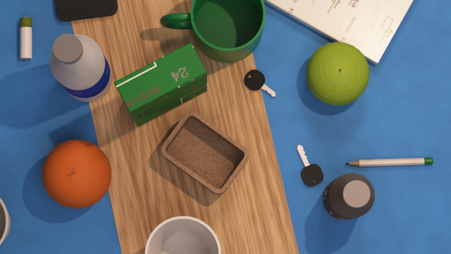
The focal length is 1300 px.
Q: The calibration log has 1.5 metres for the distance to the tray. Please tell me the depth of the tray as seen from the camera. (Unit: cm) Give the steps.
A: Depth: about 150.0 cm (your figure)
There's nothing to calculate: the depth is 150.0 cm.
